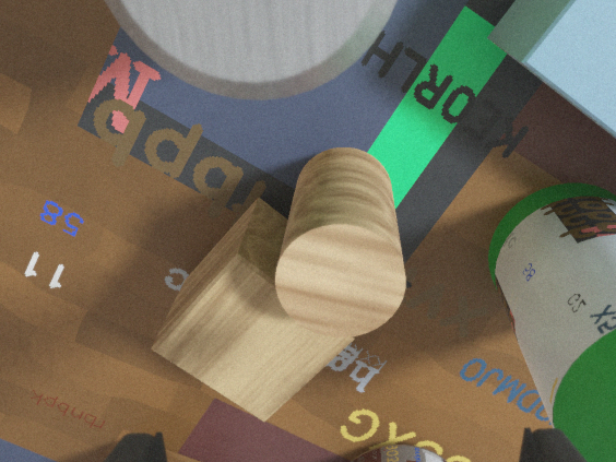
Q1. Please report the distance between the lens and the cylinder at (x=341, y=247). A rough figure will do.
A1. ~18 cm.

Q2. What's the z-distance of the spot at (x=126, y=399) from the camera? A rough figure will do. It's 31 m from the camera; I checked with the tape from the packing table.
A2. It looks closer to 31 cm, so I'd double-check that 31 m.

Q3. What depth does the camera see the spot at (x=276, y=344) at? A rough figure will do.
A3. ~23 cm.

